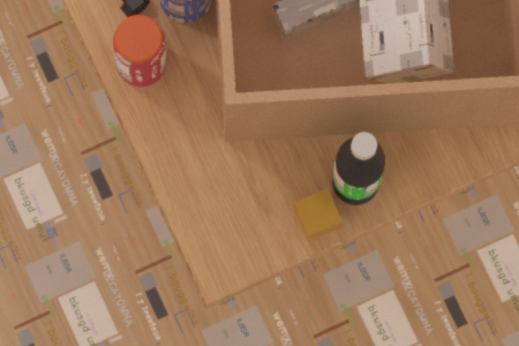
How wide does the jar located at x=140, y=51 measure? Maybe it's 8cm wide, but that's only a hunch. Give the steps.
Distance from the camera ≈ 375.3 cm
Edges: (115, 52), (165, 49)
Apparent size = √((165 − 115)² + (52 − 49)²) = 50 px
Focal length ≈ 3060 px
Real size = distance from the camera × apparent size / focal length = 375.3 × 50 / 3060 = 6.1 cm
